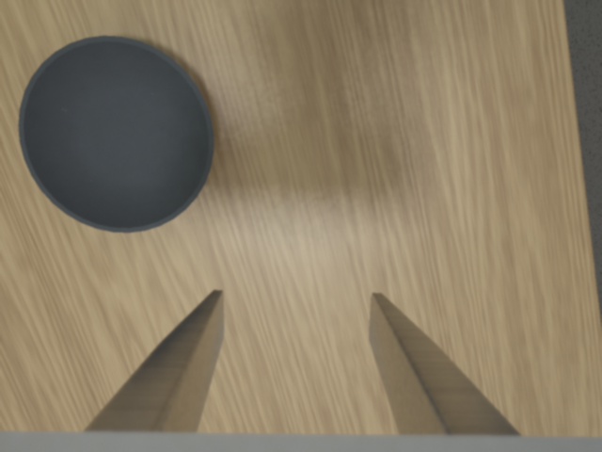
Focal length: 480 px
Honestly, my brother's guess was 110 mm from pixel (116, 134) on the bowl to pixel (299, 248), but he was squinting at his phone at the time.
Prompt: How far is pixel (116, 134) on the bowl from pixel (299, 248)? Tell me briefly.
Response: It comes to 134 mm.

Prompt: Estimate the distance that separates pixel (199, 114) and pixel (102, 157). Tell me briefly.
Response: Around 71 mm.

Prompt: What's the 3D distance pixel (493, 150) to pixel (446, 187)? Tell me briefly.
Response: Just about 37 mm.

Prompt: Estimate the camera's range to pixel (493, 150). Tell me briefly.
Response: The depth is 299 mm.

